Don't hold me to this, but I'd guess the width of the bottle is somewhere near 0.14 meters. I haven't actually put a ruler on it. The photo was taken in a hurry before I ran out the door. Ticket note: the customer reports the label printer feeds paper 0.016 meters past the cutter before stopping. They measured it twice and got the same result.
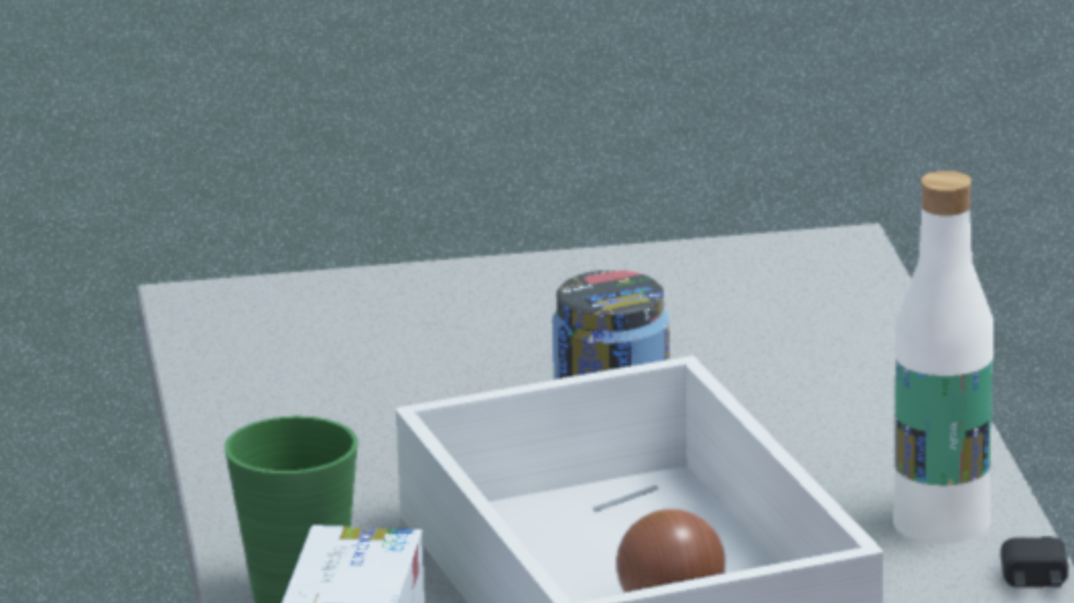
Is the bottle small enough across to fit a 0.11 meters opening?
Yes.
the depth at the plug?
2.95 meters.
